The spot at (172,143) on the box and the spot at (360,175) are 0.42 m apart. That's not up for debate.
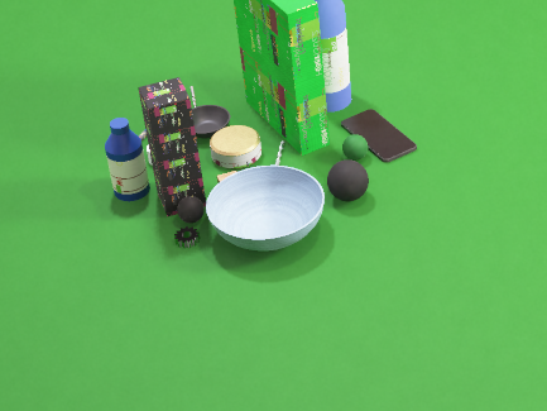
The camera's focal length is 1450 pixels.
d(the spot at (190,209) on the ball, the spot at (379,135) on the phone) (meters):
0.51
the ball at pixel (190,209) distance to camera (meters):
3.21
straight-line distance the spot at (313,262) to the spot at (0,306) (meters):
0.67
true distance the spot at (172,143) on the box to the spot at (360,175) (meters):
0.42
